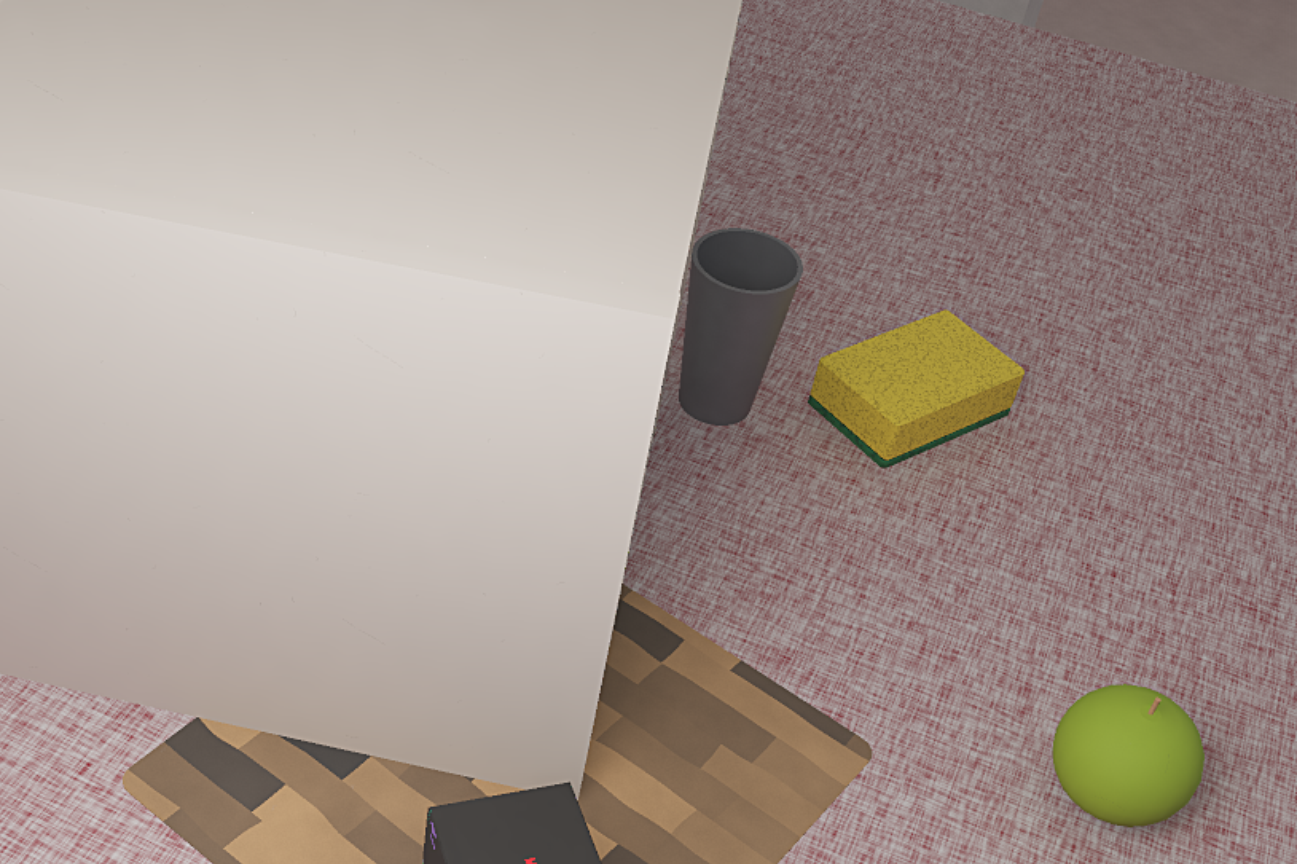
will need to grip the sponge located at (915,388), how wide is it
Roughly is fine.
0.08 m
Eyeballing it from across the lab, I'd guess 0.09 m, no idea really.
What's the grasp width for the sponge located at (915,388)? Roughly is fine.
0.08 m
